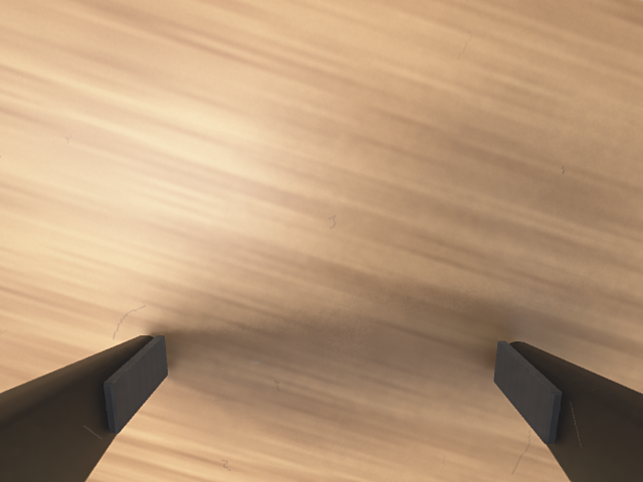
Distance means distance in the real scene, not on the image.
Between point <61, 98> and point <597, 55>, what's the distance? around 13.8 cm
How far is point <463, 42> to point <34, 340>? around 14.8 cm
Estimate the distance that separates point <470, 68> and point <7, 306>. around 14.7 cm
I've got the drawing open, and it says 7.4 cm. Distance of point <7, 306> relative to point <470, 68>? 7.4 cm
